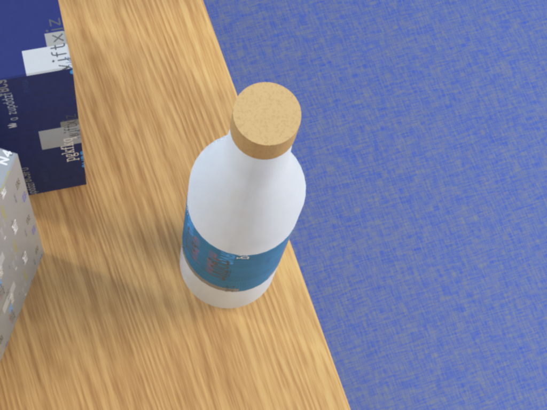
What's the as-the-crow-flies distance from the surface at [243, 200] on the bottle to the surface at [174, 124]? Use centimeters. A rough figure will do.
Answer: 20 cm
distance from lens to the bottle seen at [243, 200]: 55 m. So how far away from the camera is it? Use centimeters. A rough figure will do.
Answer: I think there's been a mix-up: it looks like 55 cm, not 55 m.
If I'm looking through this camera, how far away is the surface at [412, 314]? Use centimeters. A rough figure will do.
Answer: 147 cm
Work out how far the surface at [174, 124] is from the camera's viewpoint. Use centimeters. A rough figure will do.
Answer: 74 cm
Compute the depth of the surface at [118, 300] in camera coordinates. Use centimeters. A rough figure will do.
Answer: 70 cm
